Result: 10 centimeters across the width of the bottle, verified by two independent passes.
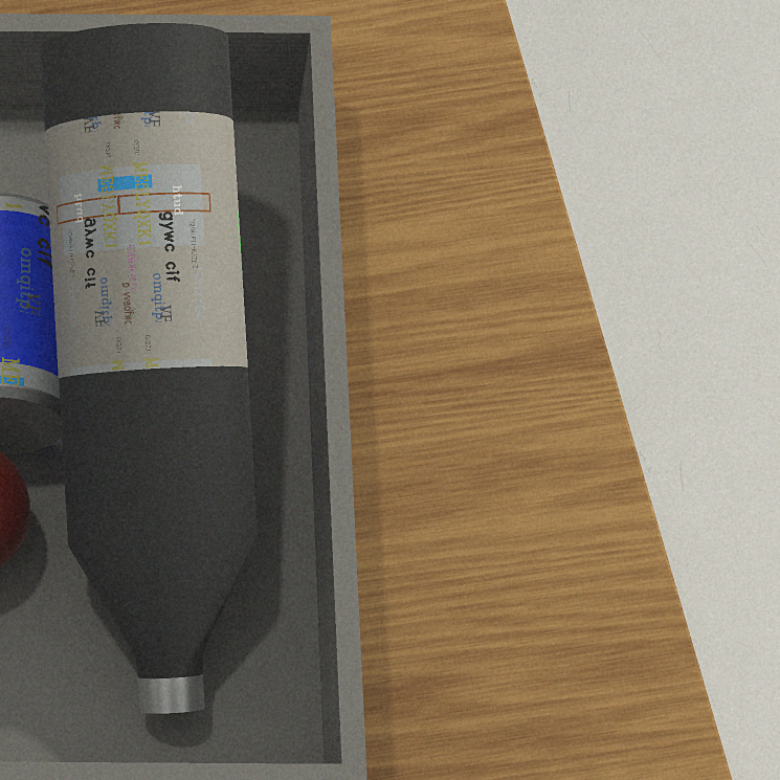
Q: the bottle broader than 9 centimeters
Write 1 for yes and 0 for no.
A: 1
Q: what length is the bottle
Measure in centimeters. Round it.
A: 36
